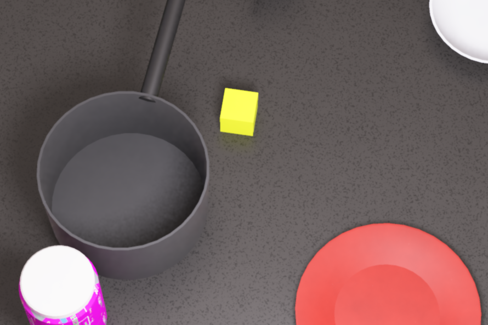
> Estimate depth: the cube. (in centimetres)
~199 cm.
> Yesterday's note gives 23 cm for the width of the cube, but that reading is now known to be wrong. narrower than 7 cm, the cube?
Yes.
